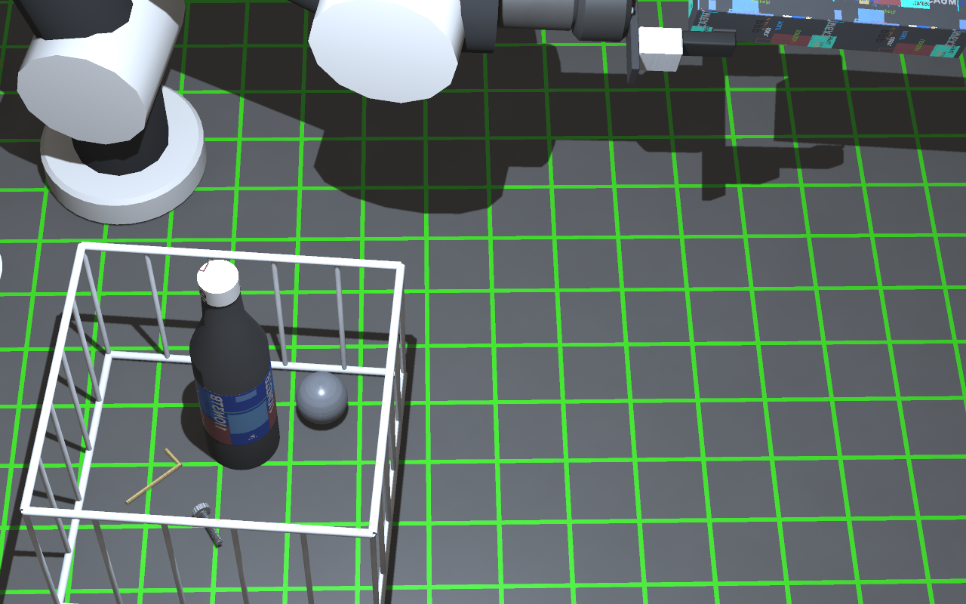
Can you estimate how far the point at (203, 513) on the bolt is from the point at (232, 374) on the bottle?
0.14 m.

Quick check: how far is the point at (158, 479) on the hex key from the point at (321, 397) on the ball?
0.15 m.

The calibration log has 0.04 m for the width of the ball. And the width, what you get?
0.04 m.

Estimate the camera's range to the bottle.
1.44 m.

